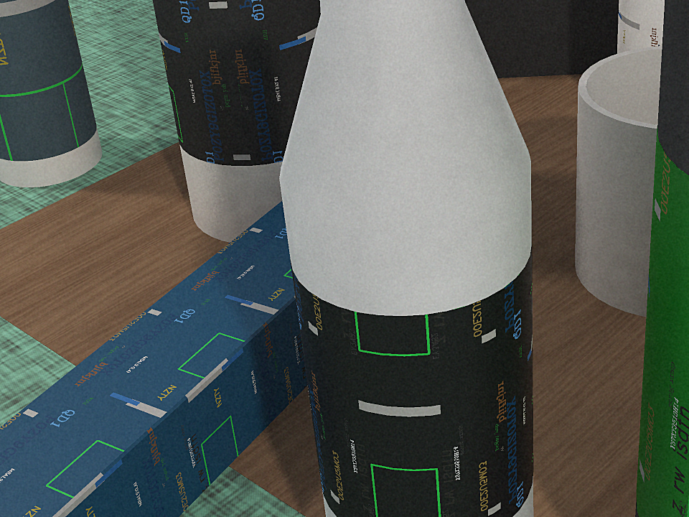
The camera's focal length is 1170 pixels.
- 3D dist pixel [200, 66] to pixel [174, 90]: 27 mm.
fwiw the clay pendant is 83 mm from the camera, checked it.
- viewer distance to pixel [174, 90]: 502 mm.
